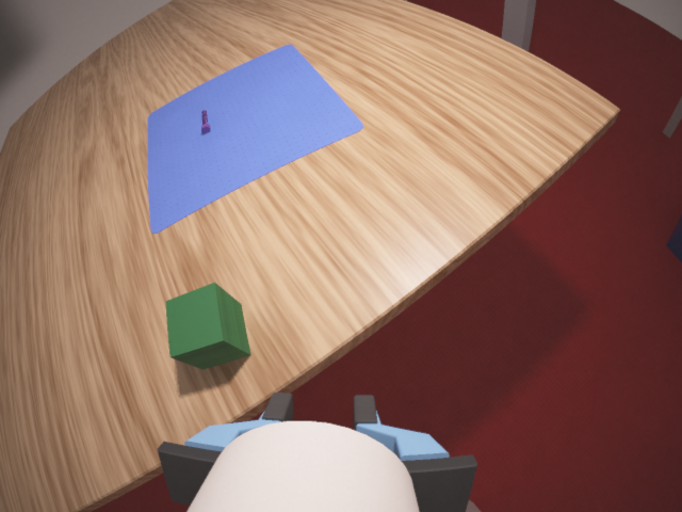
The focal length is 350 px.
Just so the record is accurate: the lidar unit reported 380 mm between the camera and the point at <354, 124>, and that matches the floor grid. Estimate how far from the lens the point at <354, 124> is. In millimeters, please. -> 380 mm.
